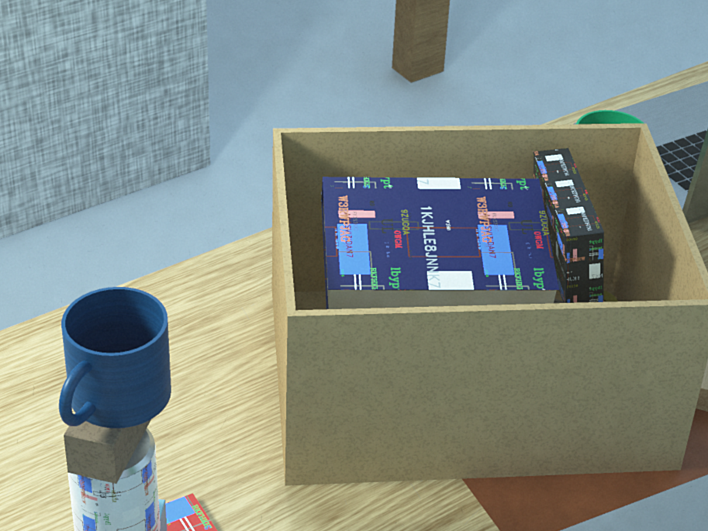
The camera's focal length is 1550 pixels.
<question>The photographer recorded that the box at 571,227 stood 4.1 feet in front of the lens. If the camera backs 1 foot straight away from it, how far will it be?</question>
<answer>5.1 feet</answer>
